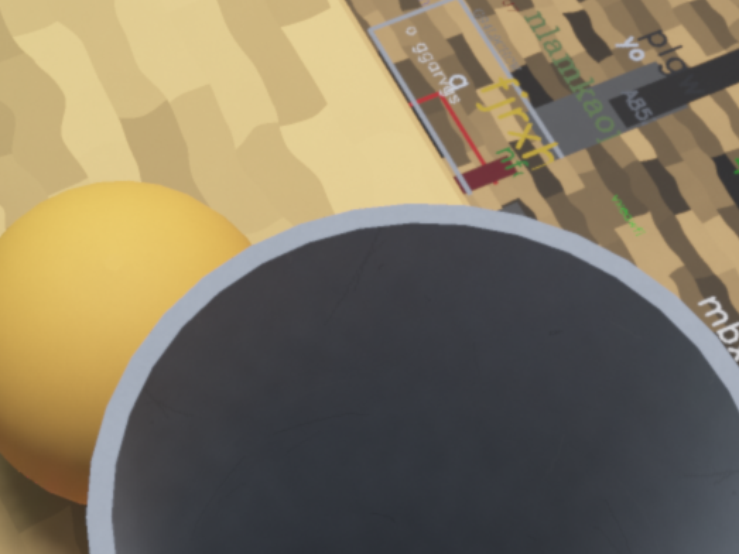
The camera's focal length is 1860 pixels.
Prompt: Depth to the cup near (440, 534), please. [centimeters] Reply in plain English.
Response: Roughly 31 cm from the viewpoint.

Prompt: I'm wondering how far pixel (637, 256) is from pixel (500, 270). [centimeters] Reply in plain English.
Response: Roughly 102.2 cm in a straight line.

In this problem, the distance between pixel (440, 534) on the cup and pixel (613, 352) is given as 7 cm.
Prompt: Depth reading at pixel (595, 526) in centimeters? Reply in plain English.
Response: 28.3 cm.

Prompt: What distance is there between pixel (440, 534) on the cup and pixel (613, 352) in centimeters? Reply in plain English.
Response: It comes to 7 cm.

